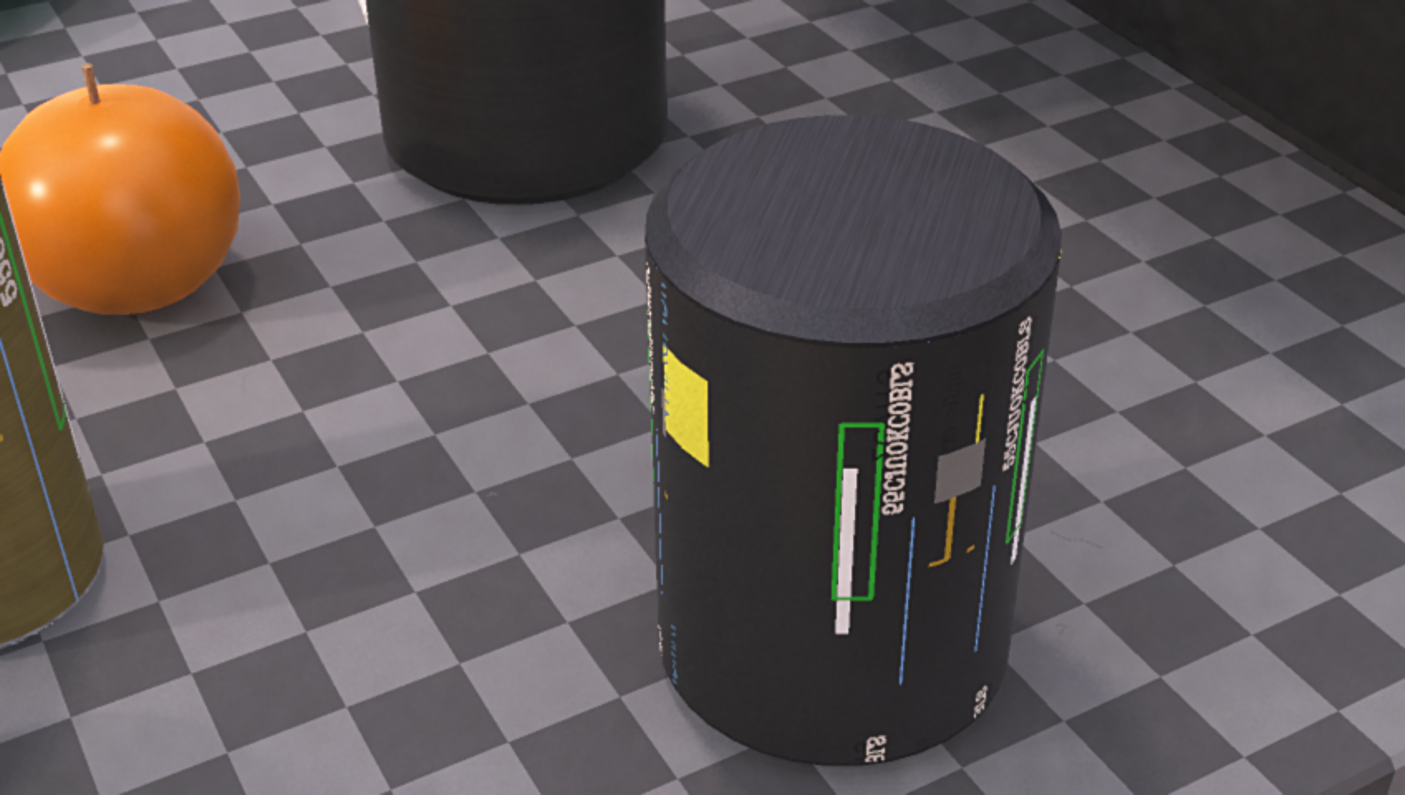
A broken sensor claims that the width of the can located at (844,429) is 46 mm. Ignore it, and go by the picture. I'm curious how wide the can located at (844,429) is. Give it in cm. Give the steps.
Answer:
Distance ~ 33.2 cm
Opposite edges: (652, 415), (1032, 464)
Apparent size = sqrt((1032 - 652)**2 + (464 - 415)**2) = 383 px
Focal length ~ 1810 px
Actual size = distance * apparent size / focal length = 33.2 * 383 / 1810 = 7.0 cm
